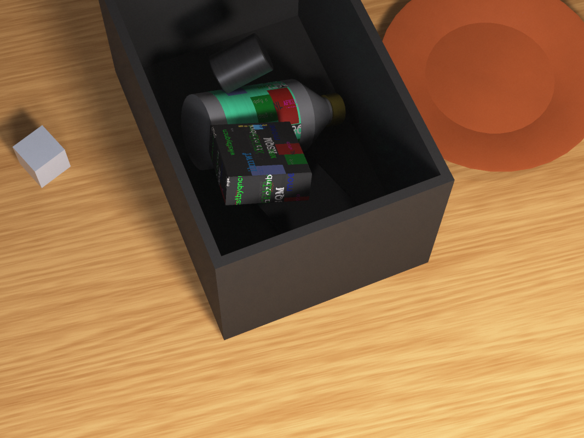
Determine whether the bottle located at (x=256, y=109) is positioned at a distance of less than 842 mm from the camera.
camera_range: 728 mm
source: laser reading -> yep
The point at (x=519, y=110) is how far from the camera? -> 804 mm
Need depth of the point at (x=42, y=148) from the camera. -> 762 mm
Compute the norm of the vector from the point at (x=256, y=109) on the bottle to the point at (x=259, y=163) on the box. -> 65 mm
